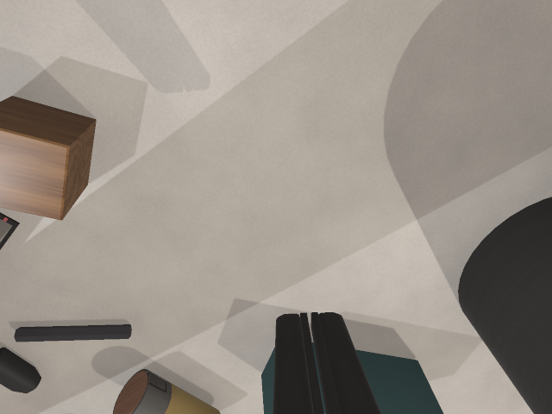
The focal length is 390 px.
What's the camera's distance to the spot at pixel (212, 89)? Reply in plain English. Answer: The camera is separated from the spot at pixel (212, 89) by 13.3 centimeters.
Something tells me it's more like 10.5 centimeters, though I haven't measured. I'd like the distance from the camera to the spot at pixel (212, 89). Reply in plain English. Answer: The scene depth at the spot at pixel (212, 89) is 13.3 centimeters.
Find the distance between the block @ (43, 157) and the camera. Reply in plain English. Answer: Seen from the camera, the block @ (43, 157) lies at a depth of 11.2 centimeters.
